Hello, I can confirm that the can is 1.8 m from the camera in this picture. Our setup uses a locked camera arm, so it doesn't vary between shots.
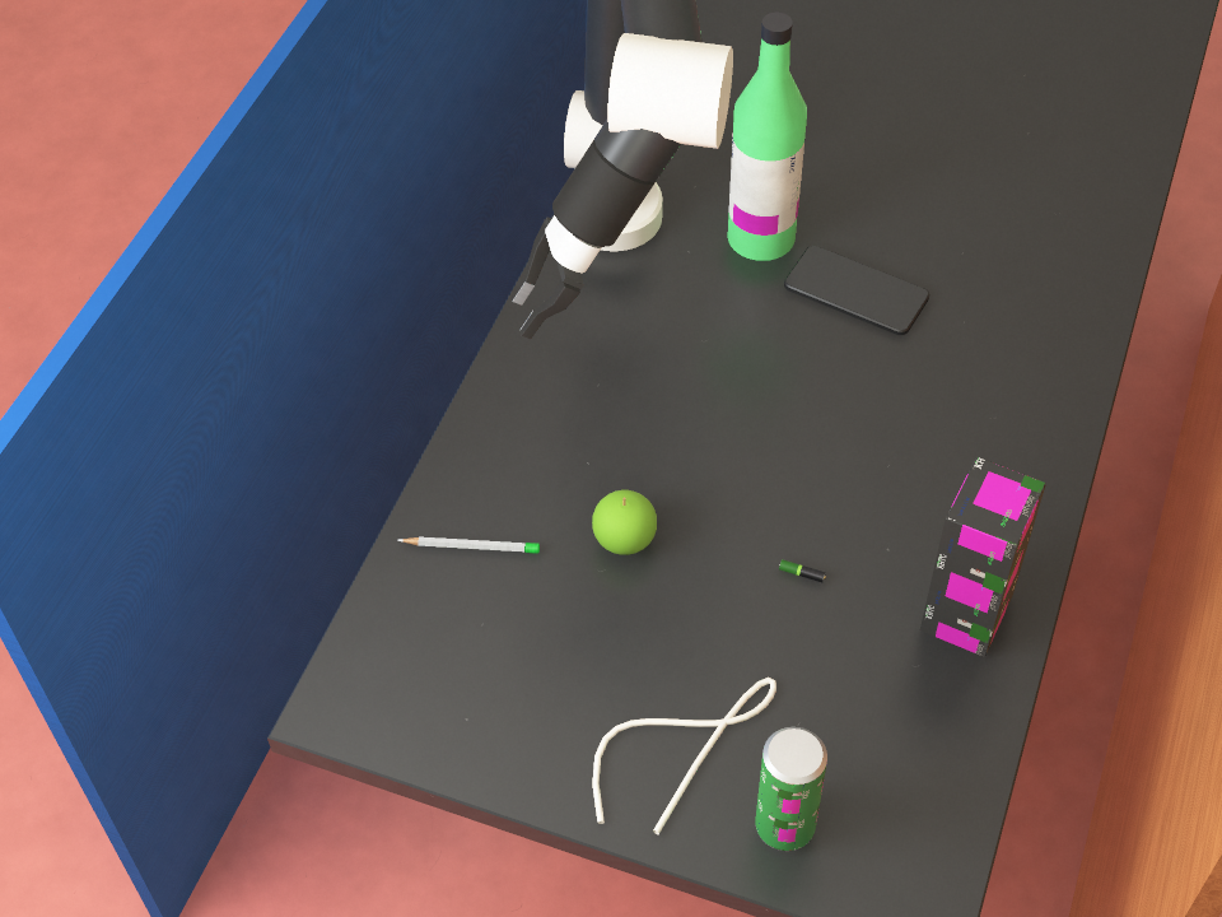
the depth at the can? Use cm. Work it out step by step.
Distance from the camera = 180.0 cm (given)
There's nothing to calculate: the depth is 180.0 cm.
